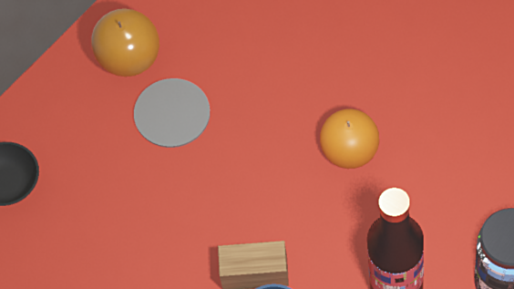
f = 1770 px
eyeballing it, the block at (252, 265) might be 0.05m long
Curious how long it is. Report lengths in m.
0.08m
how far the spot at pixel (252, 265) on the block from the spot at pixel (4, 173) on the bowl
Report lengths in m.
0.32m
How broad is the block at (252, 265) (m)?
0.05m
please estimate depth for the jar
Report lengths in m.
1.86m
